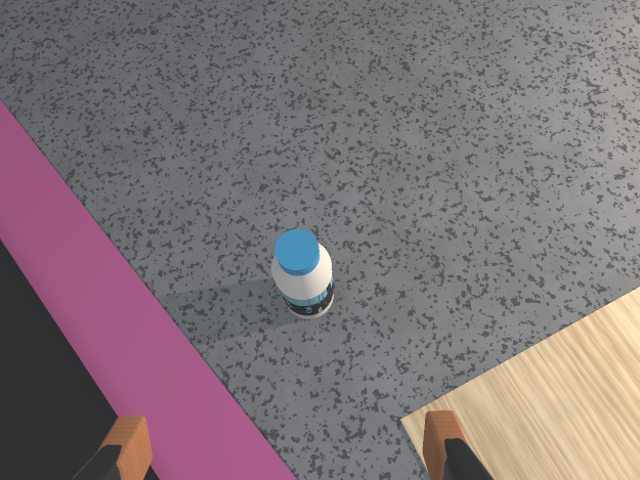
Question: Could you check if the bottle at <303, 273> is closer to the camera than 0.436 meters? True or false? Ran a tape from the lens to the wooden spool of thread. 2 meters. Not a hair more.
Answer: true

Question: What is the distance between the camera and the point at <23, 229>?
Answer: around 1.165 meters

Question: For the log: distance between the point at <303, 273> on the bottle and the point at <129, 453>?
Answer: around 0.175 meters

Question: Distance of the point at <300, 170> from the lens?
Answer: around 0.449 meters

